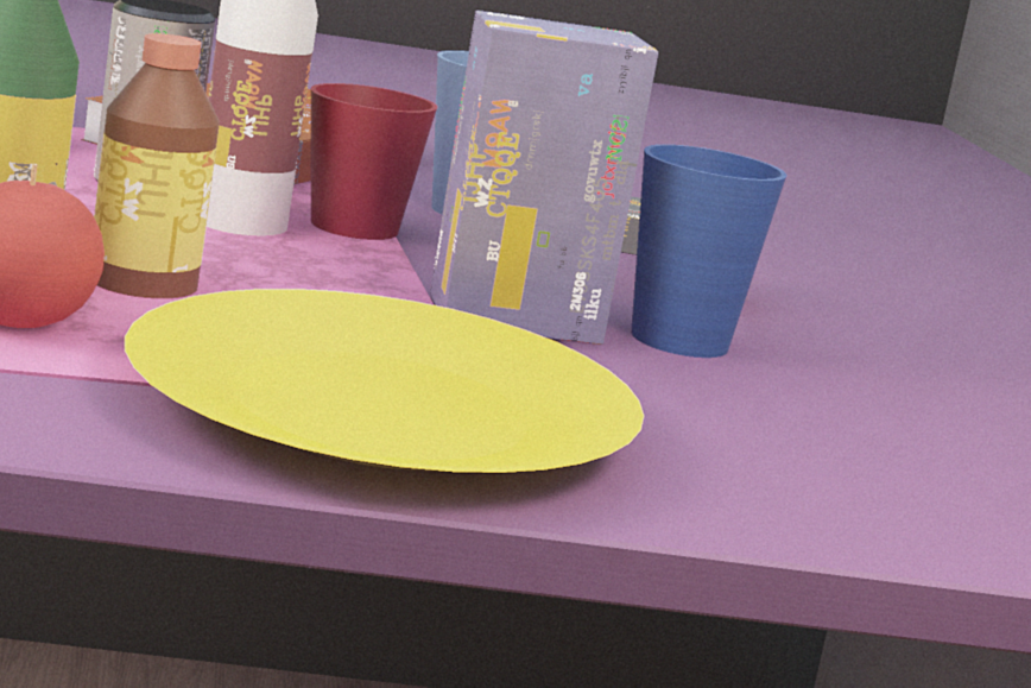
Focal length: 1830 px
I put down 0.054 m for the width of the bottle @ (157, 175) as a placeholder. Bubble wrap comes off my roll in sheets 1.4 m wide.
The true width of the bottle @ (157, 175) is 0.059 m.
